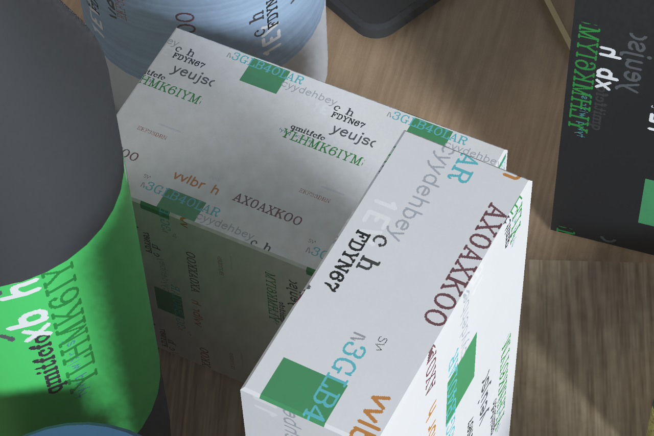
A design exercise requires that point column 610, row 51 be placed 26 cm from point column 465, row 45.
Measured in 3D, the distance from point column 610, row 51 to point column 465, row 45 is 14.3 cm.
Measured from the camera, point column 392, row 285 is 51.9 cm away.
